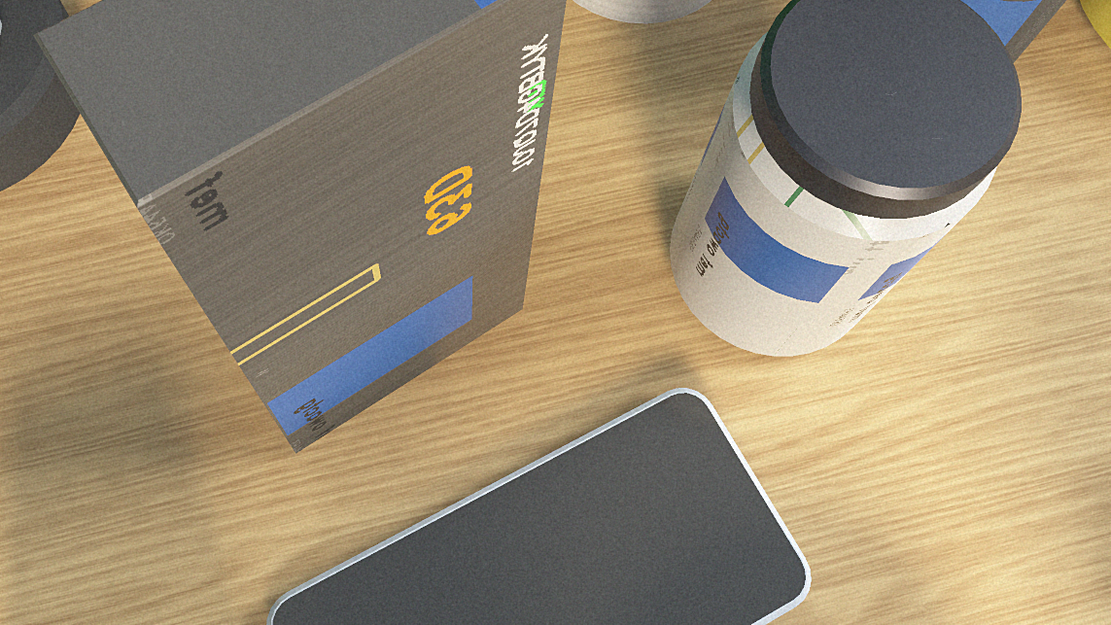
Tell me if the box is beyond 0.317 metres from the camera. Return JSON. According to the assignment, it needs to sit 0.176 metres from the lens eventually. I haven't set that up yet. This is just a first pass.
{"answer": false}

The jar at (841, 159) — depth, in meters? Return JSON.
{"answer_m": 0.263}

